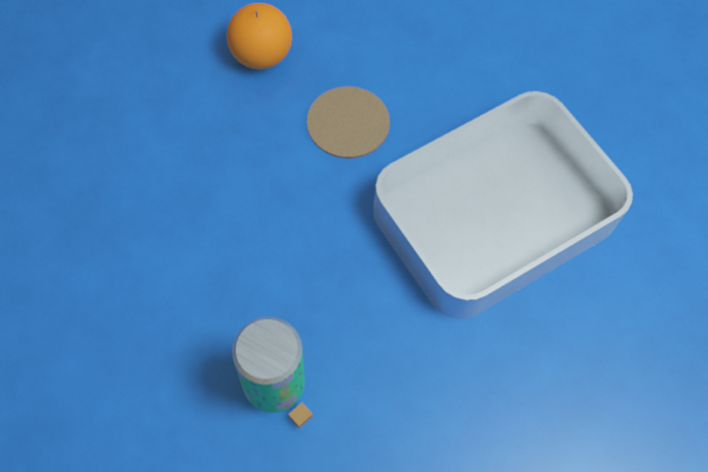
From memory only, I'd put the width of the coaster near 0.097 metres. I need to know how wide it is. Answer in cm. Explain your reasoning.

Depth ≈ 104.1 cm
Edges: (307, 122), (389, 122)
Size in the image = 389 - 307 = 82 px
Focal length ≈ 850 px
Real size = depth · size in the image / focal length = 104.1 · 82 / 850 = 10.0 cm
